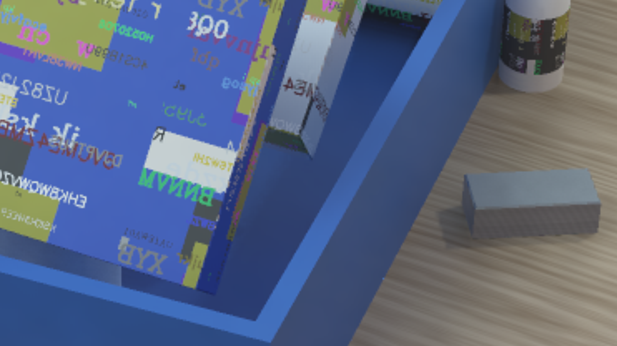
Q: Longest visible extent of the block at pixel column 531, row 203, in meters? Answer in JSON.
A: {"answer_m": 0.09}
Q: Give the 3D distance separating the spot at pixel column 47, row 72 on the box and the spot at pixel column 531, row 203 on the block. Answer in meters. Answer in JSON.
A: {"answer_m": 0.36}
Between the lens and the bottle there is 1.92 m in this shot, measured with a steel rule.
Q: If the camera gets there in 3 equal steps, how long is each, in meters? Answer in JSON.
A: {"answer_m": 0.64}
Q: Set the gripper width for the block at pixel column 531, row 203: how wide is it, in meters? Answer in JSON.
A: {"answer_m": 0.04}
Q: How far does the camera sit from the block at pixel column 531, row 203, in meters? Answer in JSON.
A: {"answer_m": 1.81}
